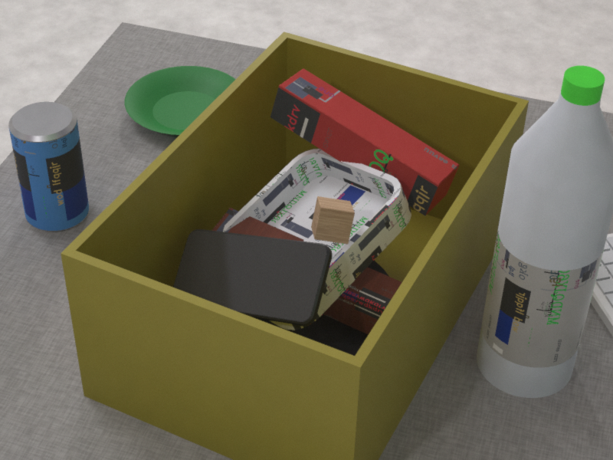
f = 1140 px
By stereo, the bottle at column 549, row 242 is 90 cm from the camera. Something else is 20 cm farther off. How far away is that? 110 cm
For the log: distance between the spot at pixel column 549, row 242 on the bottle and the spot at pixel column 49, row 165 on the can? 49.8 cm
